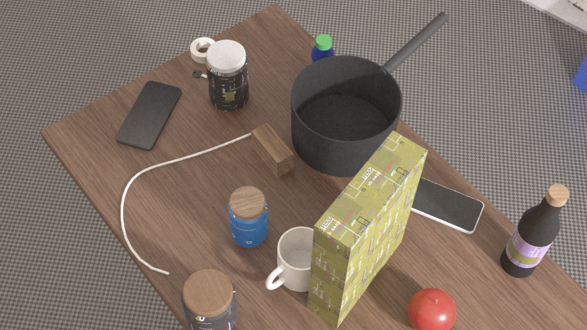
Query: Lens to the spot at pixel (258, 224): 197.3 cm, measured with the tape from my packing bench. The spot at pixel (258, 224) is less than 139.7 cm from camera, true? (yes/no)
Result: No
